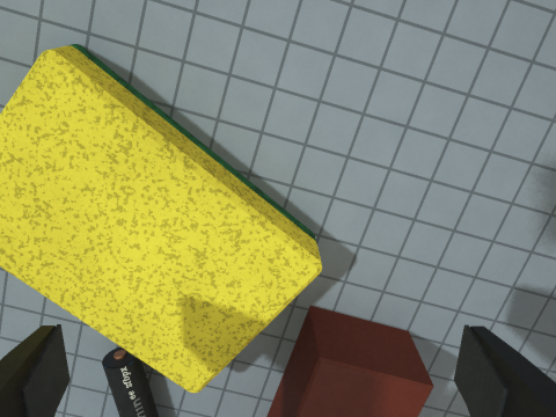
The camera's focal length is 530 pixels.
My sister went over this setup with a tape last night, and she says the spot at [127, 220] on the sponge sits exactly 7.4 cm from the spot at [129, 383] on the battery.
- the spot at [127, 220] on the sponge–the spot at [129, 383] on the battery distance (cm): 7.4
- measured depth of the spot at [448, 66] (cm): 17.4
